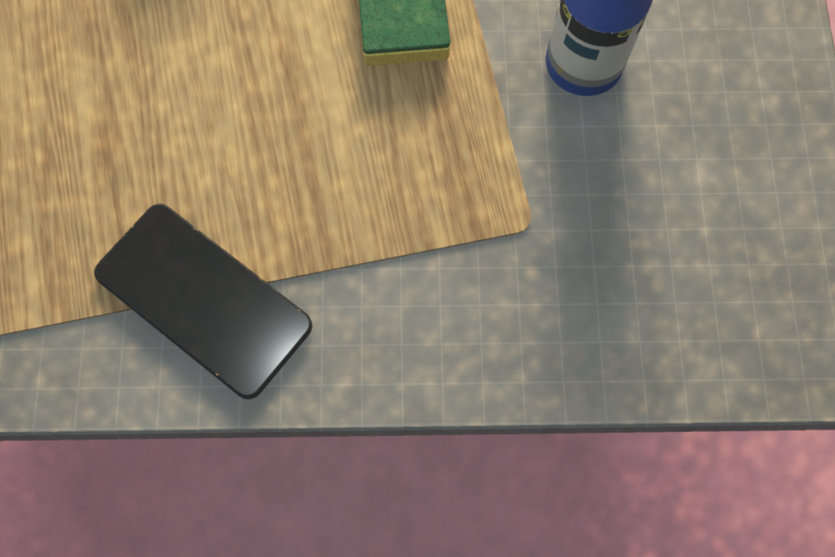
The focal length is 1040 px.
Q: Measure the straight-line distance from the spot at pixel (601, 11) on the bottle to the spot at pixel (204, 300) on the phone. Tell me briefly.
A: Roughly 0.34 metres.
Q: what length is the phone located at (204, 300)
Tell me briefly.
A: Approximately 0.152 metres.
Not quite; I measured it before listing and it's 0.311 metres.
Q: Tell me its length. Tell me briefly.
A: 0.311 metres end to end.
